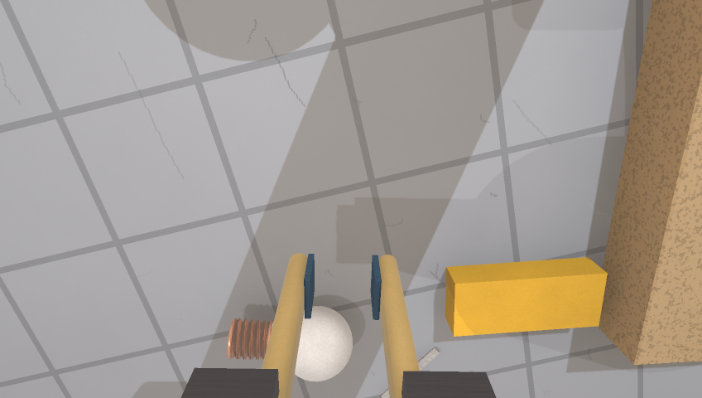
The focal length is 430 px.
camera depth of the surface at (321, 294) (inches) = 7.6
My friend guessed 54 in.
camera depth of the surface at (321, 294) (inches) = 7.6
